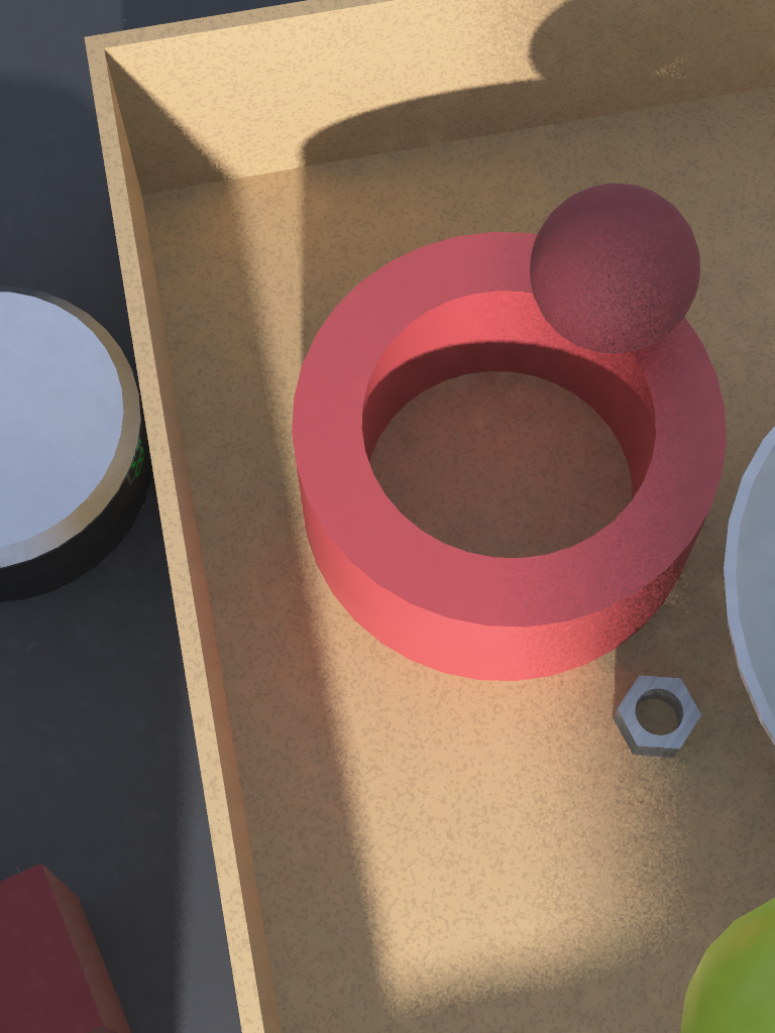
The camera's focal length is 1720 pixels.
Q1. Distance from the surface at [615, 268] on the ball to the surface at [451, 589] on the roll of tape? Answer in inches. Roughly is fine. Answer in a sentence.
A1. In the real scene, the surface at [451, 589] on the roll of tape and the surface at [615, 268] on the ball are separated by 3 inches, point to point.

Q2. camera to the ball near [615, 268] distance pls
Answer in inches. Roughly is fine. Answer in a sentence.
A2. Relative to the camera, the ball near [615, 268] sits at a depth of 16 inches.

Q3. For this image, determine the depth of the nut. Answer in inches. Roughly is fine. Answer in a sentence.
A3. Measured from the camera, the nut is 18 inches away.

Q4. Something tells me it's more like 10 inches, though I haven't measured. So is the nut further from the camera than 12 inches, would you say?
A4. yes

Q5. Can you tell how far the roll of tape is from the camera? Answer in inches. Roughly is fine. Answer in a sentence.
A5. The distance from the camera to the roll of tape is 17 inches.

